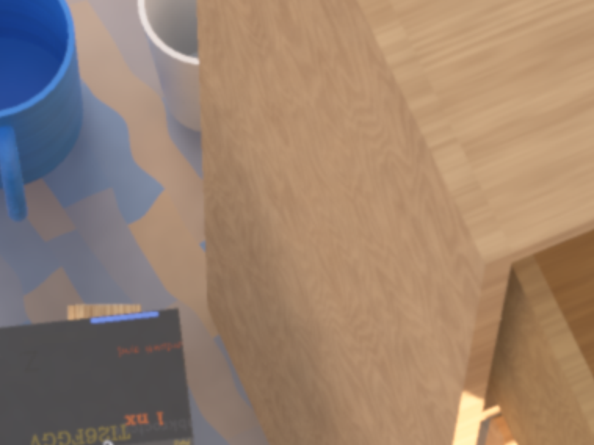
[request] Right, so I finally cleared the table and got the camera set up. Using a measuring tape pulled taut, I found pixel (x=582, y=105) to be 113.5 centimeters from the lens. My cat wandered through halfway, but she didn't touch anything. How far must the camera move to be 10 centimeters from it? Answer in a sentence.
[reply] Going by the figure you gave, it's 103.5 centimeters.
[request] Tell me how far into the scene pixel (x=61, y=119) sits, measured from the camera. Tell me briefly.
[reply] Depth: 180.6 centimeters.
